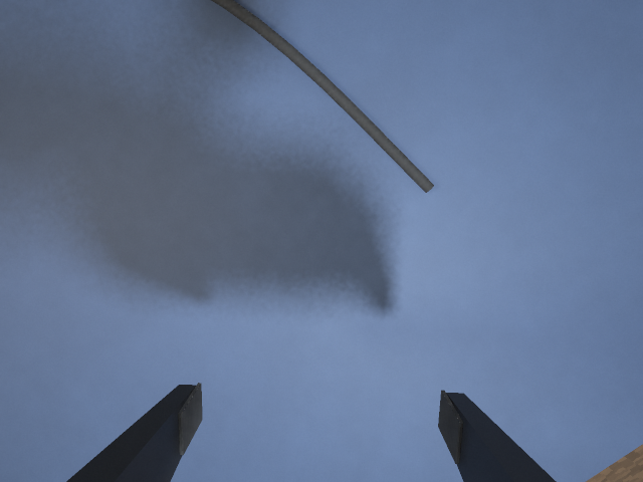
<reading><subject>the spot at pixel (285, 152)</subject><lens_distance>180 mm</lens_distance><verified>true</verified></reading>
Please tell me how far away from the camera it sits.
That's 180 mm.
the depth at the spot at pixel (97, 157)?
186 mm from the camera.
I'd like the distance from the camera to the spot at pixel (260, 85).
The depth is 176 mm.
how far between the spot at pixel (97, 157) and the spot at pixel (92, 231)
It comes to 42 mm.
